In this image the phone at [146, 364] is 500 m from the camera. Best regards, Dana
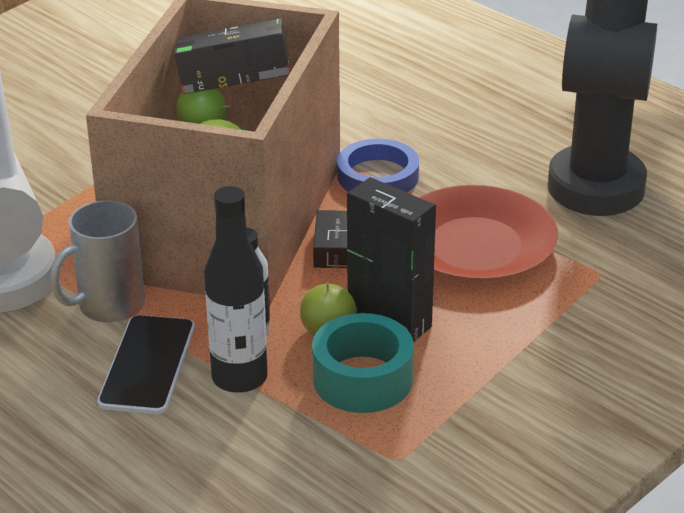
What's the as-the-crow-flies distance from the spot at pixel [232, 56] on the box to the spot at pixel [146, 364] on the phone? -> about 0.38 m
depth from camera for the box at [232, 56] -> about 1.85 m
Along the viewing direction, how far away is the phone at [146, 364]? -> That 500 m doesn't fit this picture. I'd estimate 1.72 m.
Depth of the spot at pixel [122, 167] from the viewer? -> about 1.75 m
